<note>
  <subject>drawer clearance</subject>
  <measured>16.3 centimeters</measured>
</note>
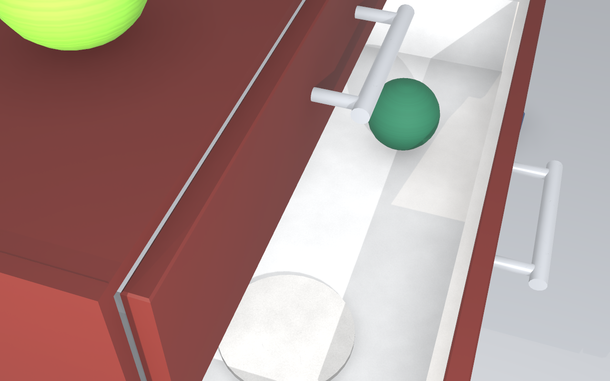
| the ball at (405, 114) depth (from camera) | 54.3 centimeters |
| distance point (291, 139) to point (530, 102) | 49.7 centimeters |
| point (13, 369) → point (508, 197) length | 51.3 centimeters |
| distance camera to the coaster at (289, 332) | 46 centimeters |
